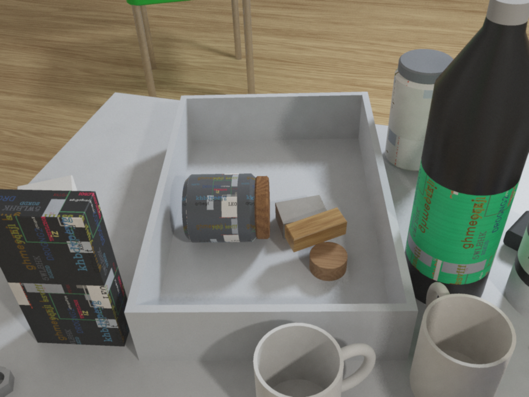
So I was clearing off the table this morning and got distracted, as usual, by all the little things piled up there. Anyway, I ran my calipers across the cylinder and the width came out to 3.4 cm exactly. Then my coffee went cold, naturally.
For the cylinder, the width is 3.4 cm.
